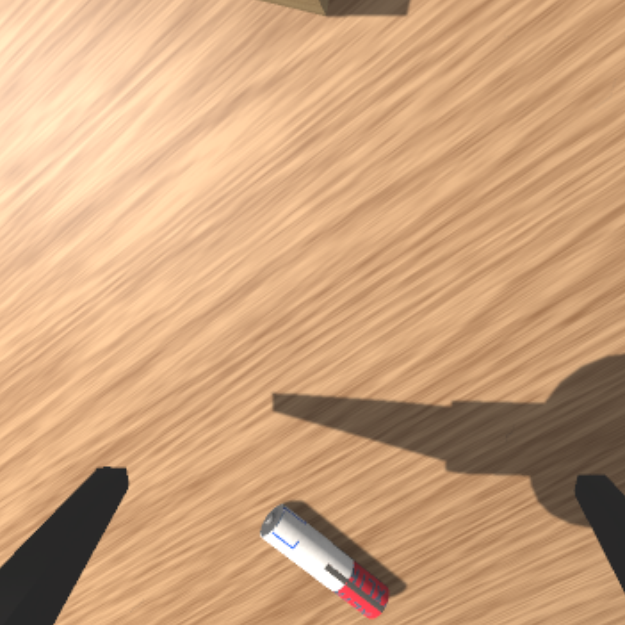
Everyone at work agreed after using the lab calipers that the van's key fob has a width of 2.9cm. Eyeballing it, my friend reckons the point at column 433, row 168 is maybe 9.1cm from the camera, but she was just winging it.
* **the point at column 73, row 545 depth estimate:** 8.5cm
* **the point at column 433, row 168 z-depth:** 11cm
